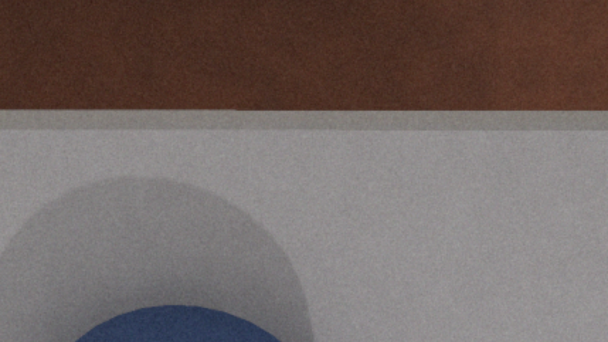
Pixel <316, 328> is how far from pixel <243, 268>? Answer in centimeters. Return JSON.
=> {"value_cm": 3.1}
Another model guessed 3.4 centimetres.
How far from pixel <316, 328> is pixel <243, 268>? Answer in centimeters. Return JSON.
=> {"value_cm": 3.1}
